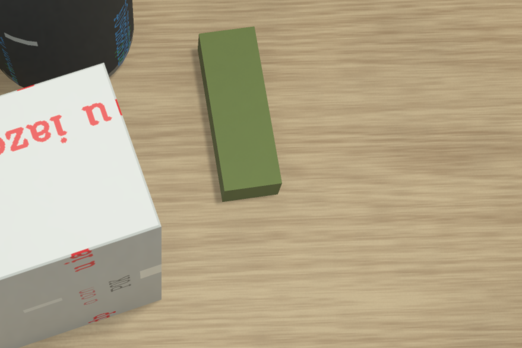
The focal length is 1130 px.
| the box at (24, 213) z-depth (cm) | 42 |
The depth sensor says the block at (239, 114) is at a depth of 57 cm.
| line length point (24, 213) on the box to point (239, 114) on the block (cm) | 19 |
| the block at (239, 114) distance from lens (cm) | 57 |
